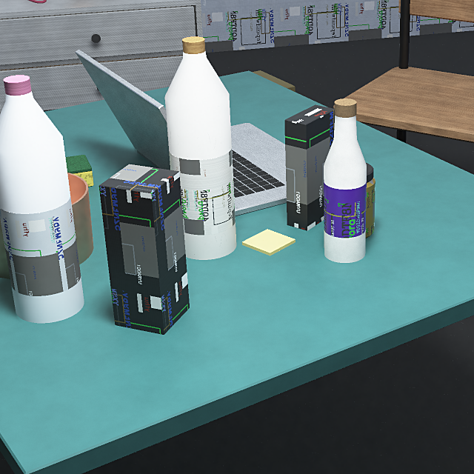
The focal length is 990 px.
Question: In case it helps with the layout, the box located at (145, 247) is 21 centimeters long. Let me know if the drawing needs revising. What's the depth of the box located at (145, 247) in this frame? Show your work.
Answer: True span ~ 21.0 cm (given)
Endpoints: (138, 165), (151, 332)
Apparent span = sqrt((151 - 138)**2 + (332 - 165)**2) = 168 px
Depth = focal length * true span / apparent span = 990 * 21.0 / 168 = 123.8 cm
